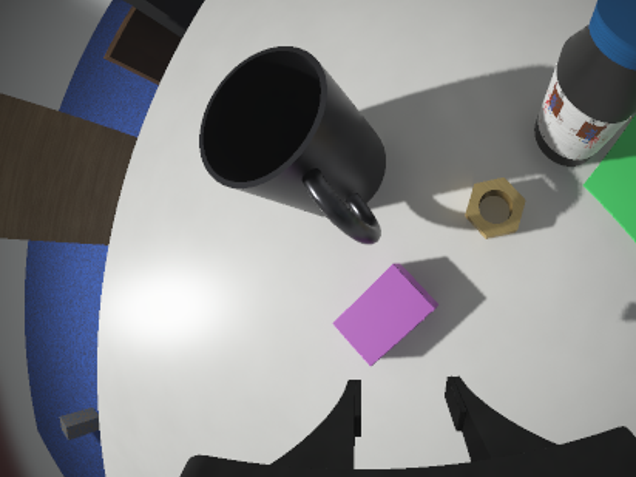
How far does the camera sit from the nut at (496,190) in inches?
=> Around 7 in
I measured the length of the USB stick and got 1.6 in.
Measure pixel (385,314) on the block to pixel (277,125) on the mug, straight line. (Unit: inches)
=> Around 6 in
